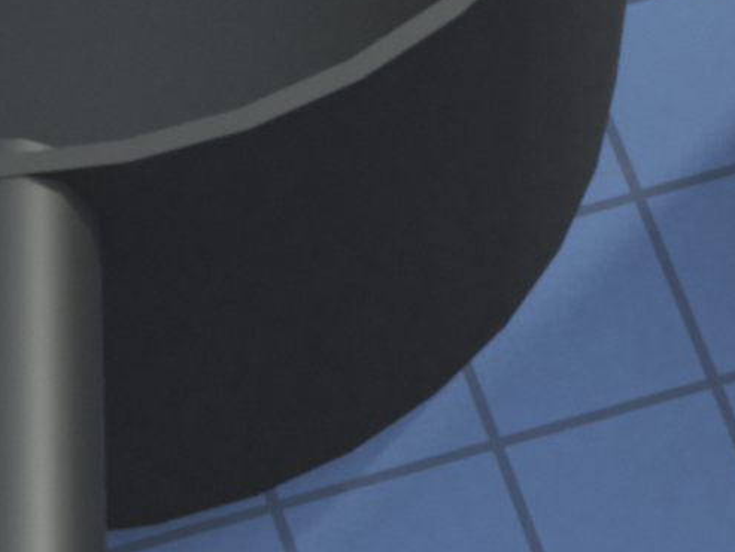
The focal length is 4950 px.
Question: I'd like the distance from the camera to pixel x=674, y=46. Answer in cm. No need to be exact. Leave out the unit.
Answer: 70

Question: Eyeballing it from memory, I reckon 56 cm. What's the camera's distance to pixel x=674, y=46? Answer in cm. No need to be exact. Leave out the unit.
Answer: 70

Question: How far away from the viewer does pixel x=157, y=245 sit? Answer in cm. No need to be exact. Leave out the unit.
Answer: 59

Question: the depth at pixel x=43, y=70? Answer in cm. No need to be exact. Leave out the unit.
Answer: 69

